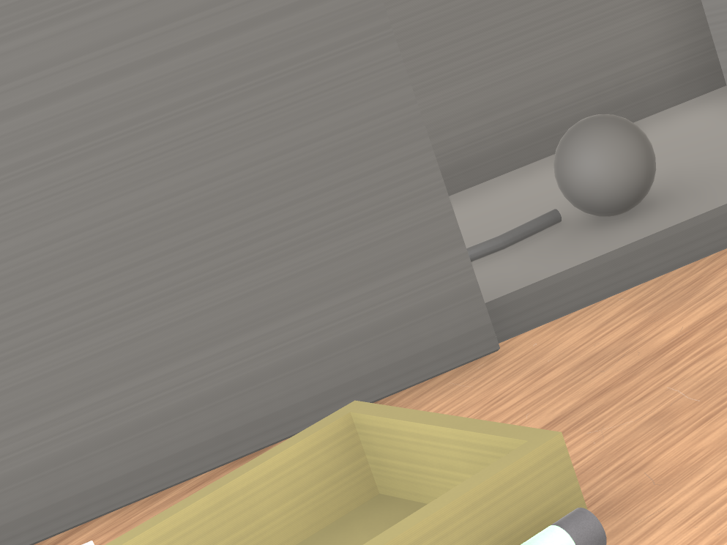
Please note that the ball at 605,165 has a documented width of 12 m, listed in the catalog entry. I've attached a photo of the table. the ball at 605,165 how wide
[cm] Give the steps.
12 m can't be right, so I'll go by the picture.
Depth ≈ 86.8 cm
Opposite edges: (553, 165), (655, 165)
Size in the image = 655 - 553 = 102 px
Focal length ≈ 2090 px
True size = depth · size in the image / focal length = 86.8 · 102 / 2090 = 4.2 cm
